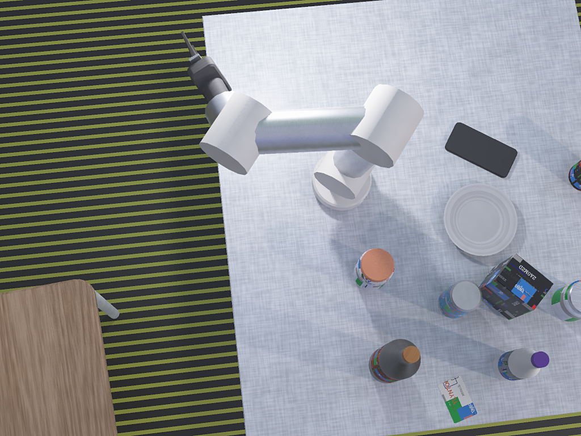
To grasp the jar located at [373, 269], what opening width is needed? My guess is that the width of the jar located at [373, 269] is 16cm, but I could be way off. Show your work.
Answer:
Distance ≈ 180.2 cm
Endpoints: (360, 256), (386, 281)
Apparent size = √((386 - 360)² + (281 - 256)²) = 36 px
Focal length ≈ 890 px
True size = distance · apparent size / focal length = 180.2 · 36 / 890 = 7.3 cm
